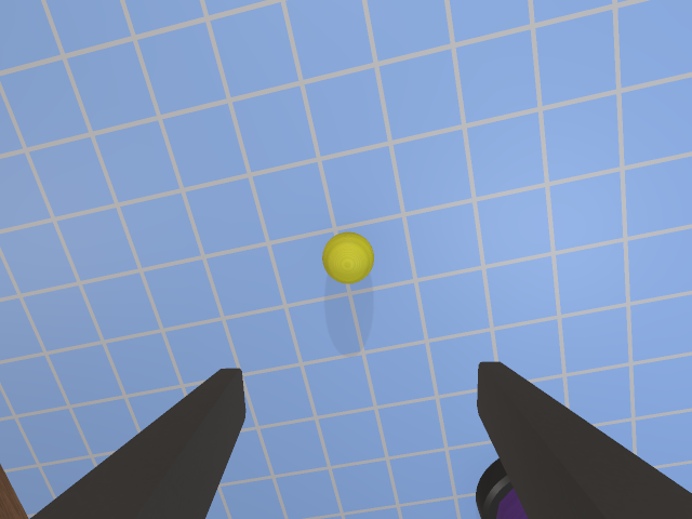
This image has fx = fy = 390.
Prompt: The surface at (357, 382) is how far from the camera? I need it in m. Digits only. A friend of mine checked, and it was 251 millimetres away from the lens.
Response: 0.251

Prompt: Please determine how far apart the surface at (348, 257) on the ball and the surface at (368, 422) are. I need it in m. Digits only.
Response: 0.123

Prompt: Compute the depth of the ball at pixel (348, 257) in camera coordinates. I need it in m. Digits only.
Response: 0.201

